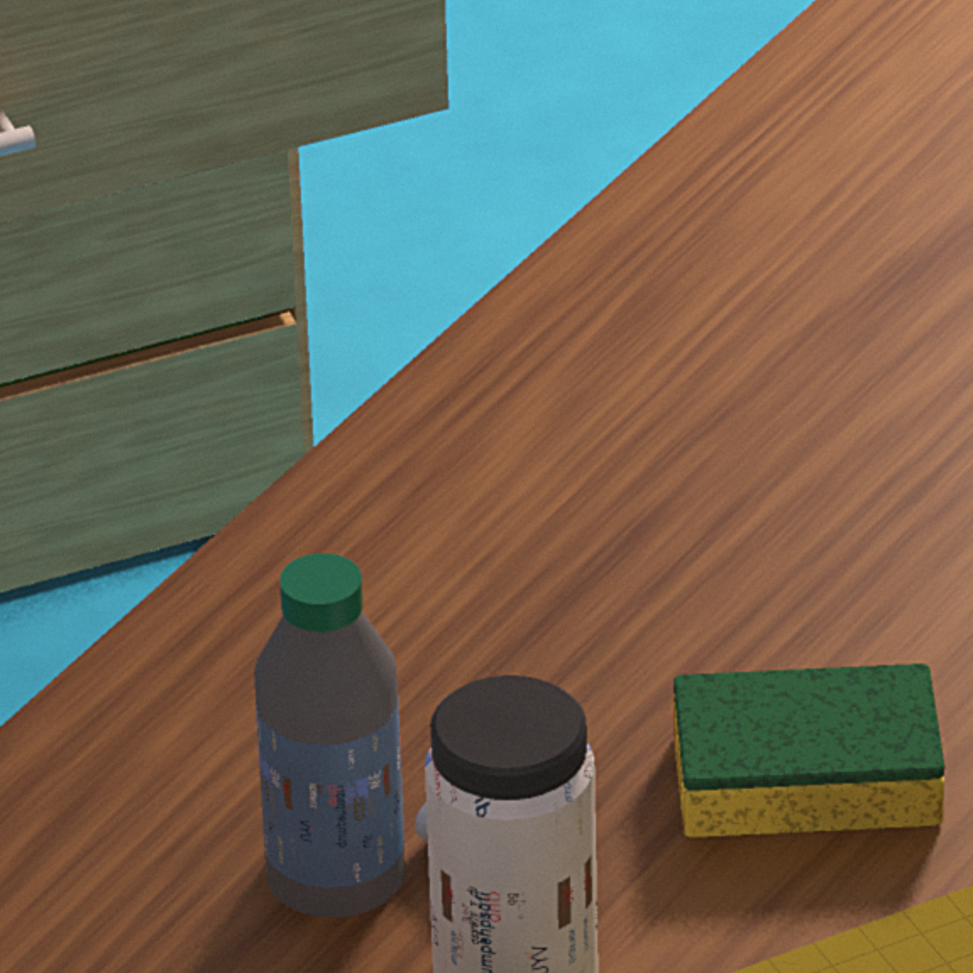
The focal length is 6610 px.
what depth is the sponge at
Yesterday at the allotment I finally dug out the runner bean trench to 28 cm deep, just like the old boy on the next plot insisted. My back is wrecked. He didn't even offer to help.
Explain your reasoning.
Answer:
Physical size ~ 10.0 cm
Opposite edges: (676, 756), (940, 744)
Apparent size = sqrt((940 - 676)**2 + (756 - 744)**2) = 264 px
Distance = focal length * physical size / apparent size = 6610 * 10.0 / 264 = 250.4 cm
